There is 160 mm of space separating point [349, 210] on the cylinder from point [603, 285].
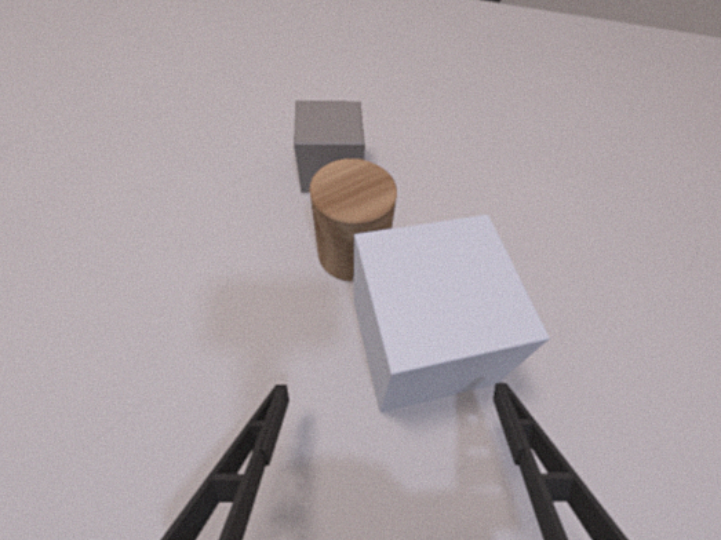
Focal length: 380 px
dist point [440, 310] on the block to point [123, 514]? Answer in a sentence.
Measured in 3D, the distance from point [440, 310] on the block to point [123, 514] is 149 mm.
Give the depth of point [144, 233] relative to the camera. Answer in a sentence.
Point [144, 233] sits 230 mm from the camera.
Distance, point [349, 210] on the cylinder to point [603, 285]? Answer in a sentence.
The direct distance between point [349, 210] on the cylinder and point [603, 285] works out to 160 mm.
